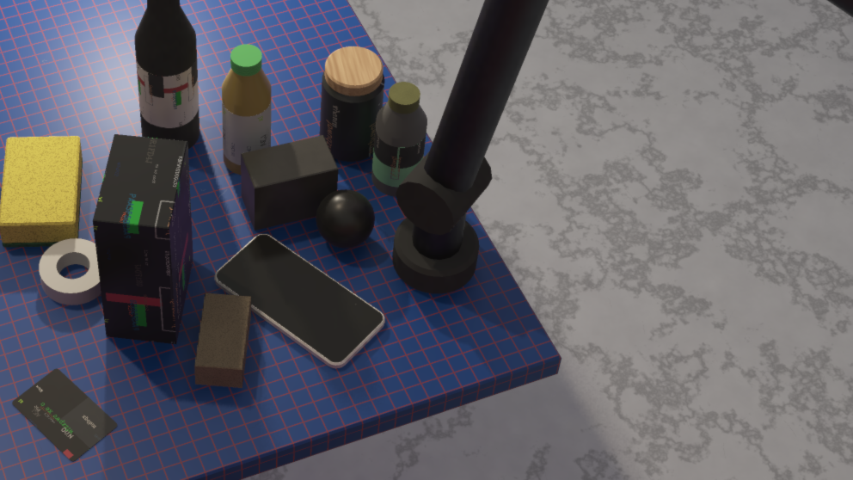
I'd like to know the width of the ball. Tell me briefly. Width-wise, the ball comes in at 0.06 m.
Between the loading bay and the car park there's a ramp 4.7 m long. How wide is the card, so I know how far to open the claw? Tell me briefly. The card has a width of 0.05 m.
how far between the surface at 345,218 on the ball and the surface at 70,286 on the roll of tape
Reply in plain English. Straight-line distance, the surface at 345,218 on the ball to the surface at 70,286 on the roll of tape: 0.27 m.
